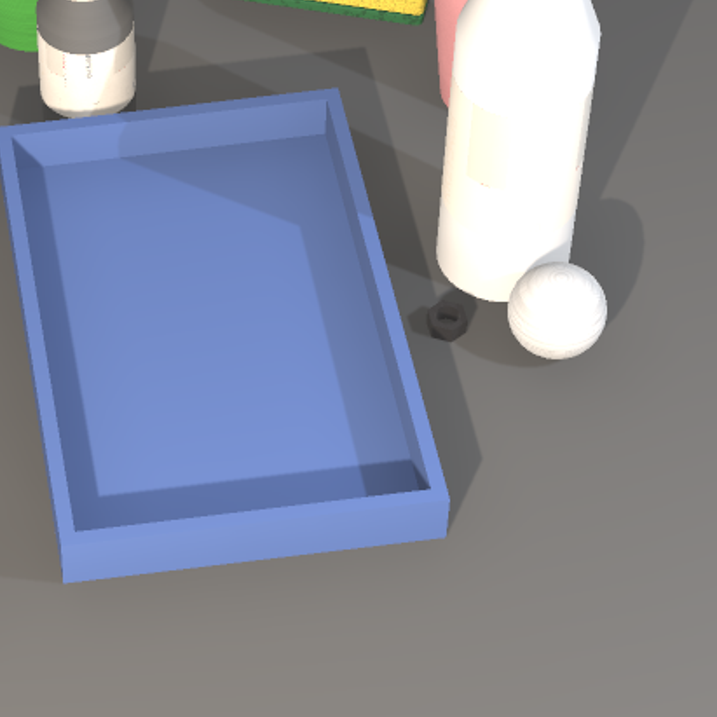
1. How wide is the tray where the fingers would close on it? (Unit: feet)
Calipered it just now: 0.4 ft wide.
0.4
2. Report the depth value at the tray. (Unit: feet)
3.2
